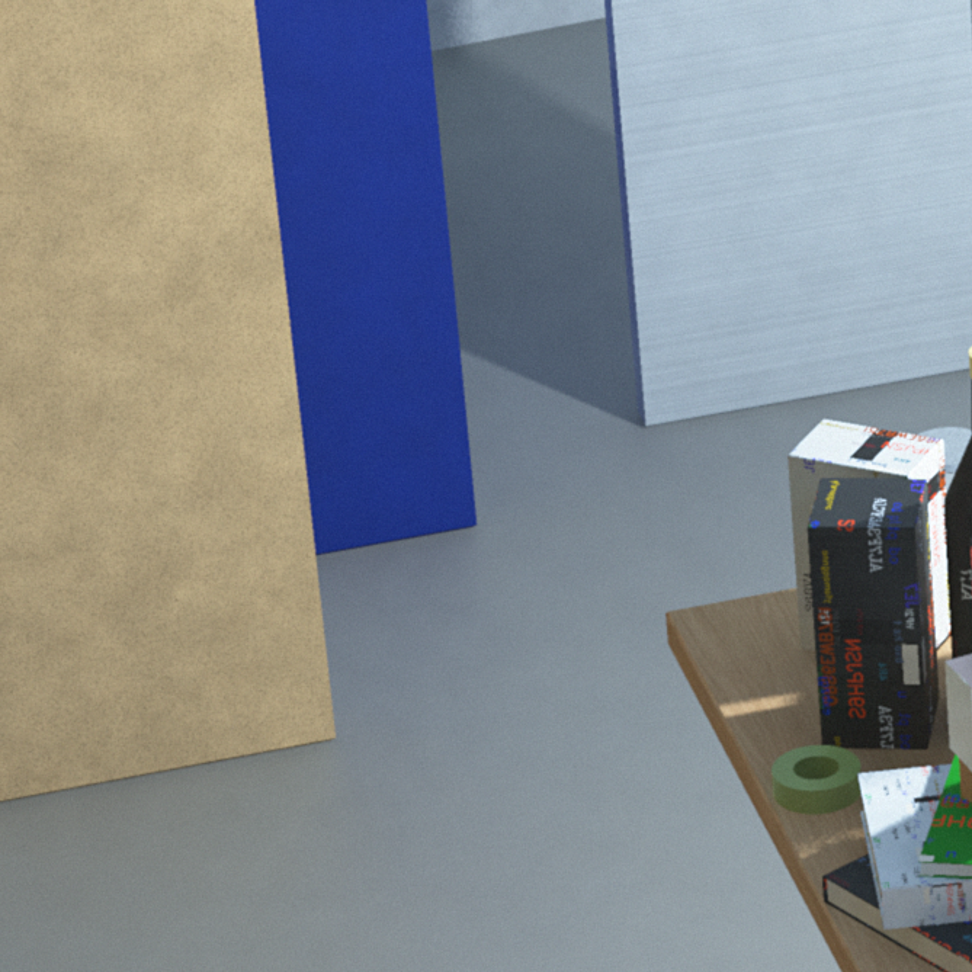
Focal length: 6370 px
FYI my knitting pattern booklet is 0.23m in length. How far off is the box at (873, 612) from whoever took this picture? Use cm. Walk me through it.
Physical size ≈ 19.2 cm
Opposite edges: (865, 479), (881, 748)
Apparent size = √((881 − 865)² + (748 − 479)²) = 269 px
Depth = focal length × physical size ÷ apparent size = 6370 × 19.2 ÷ 269 = 454.7 cm
